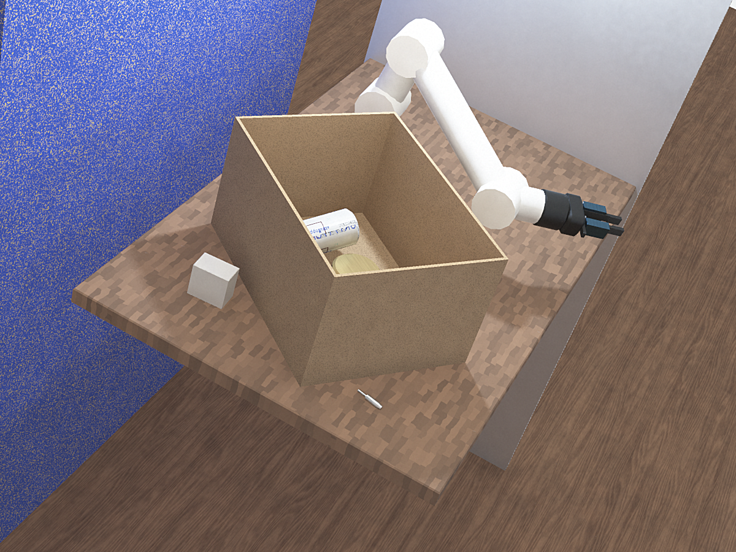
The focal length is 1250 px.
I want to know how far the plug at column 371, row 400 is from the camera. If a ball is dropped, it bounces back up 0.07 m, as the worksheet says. 1.9 m.
